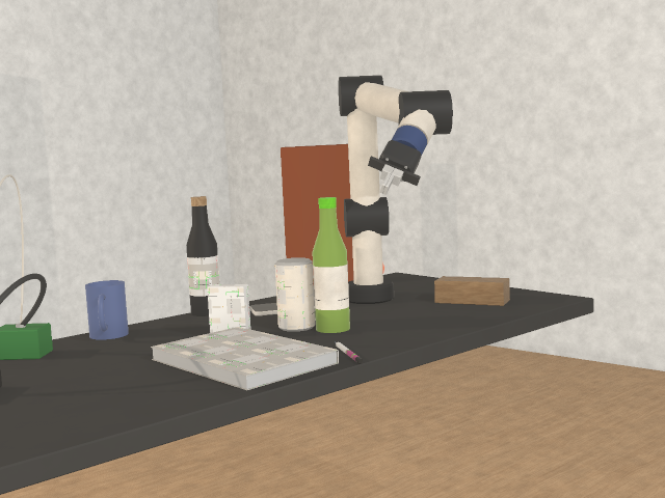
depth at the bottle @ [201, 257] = 1.579 meters.
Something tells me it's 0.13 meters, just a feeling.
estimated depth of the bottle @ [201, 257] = 1.579 meters.
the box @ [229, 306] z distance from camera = 1.396 meters.
